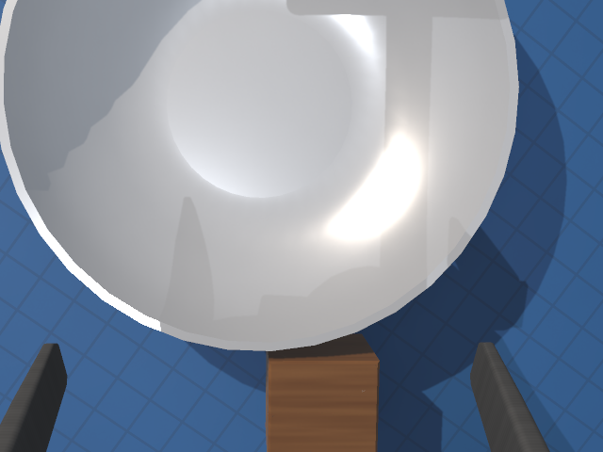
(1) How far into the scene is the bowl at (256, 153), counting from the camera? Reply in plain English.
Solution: 9.6 in from the camera.
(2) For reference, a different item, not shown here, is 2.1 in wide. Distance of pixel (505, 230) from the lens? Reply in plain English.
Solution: Pixel (505, 230) sits about 10.1 in away.
